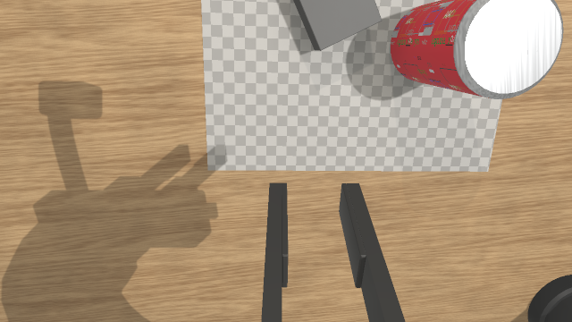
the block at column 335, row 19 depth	28.4 cm.
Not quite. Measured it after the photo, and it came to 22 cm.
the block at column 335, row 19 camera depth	22 cm.
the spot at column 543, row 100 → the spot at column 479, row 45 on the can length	15.2 cm.
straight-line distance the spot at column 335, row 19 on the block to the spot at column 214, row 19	8.1 cm.
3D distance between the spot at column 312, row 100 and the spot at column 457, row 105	10.7 cm.
